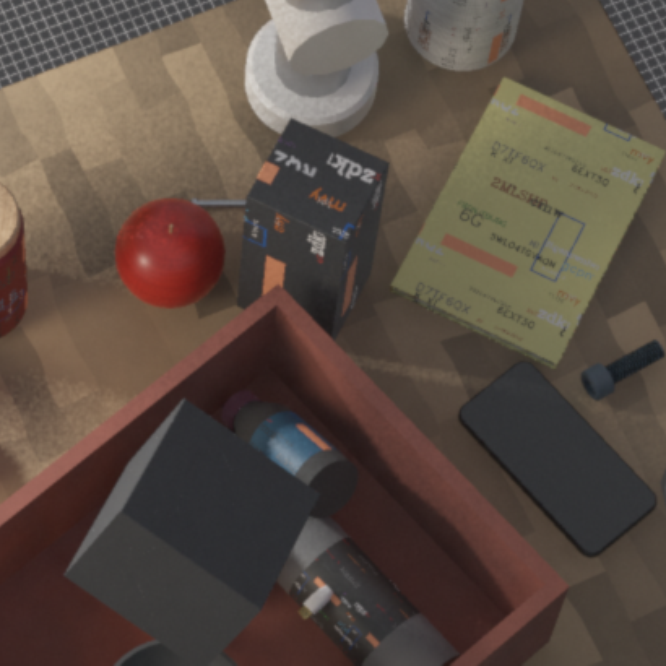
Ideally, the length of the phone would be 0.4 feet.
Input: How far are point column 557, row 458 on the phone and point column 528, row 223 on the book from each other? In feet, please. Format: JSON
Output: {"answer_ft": 0.6}
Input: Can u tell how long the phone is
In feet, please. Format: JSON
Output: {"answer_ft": 0.5}
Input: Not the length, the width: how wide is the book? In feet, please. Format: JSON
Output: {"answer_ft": 0.4}
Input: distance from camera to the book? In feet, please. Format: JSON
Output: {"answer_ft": 8.6}
